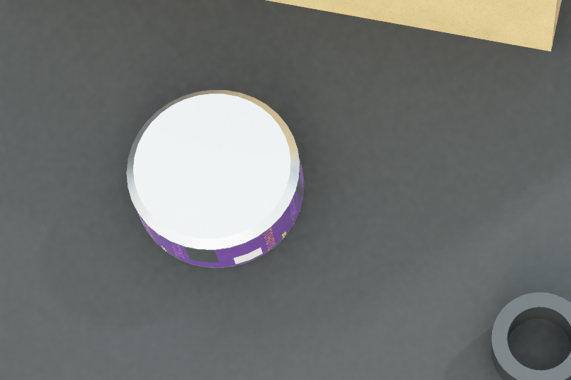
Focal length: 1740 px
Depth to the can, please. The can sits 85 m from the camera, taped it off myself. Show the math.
85 m can't be right, so I'll go by the picture.
Actual size ≈ 8.4 cm
Edge pixels: (139, 217), (294, 139)
Size in pixels = √((294 - 139)² + (217 - 139)²) = 174 px
Depth = focal length × actual size / size in pixels = 1740 × 8.4 / 174 = 84.0 cm
